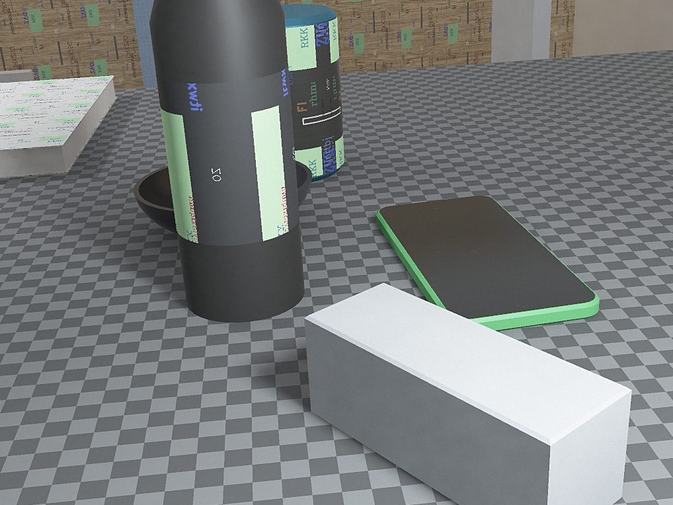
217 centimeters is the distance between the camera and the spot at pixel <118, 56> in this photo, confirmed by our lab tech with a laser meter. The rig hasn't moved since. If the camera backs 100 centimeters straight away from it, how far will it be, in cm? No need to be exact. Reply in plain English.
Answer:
It works out to 317 centimeters.
